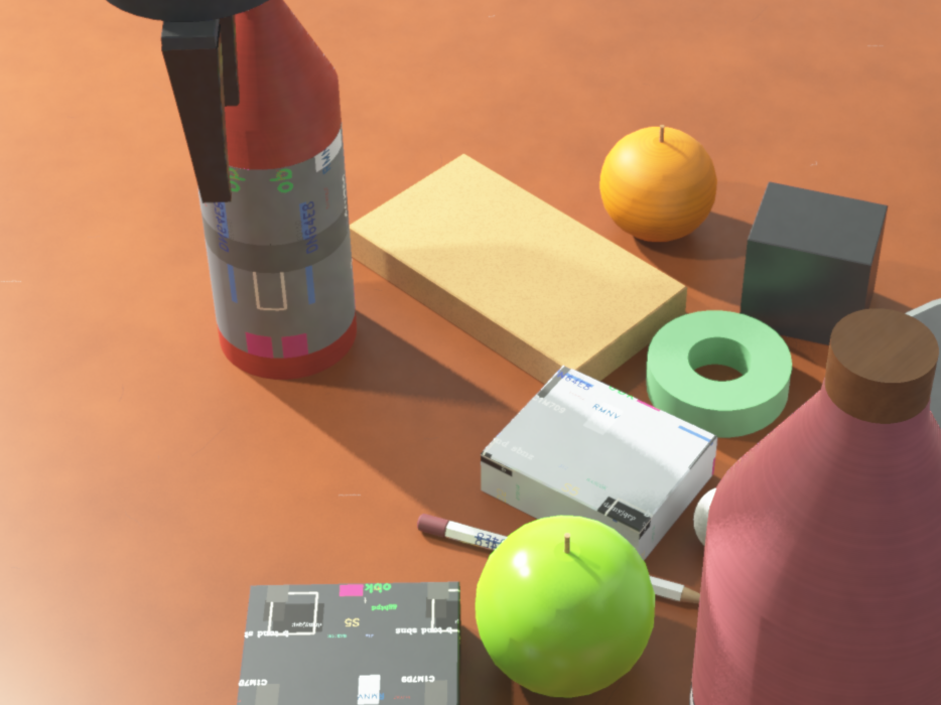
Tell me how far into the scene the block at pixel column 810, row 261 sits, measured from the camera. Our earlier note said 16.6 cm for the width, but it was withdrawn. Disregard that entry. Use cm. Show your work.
Real size ≈ 6.6 cm
Endpoints: (746, 252), (875, 278)
Size in pixels = √((875 − 746)² + (278 − 252)²) = 132 px
Focal length ≈ 1900 px
Distance from the camera = focal length × real size ÷ size in pixels = 1900 × 6.6 ÷ 132 = 95.0 cm
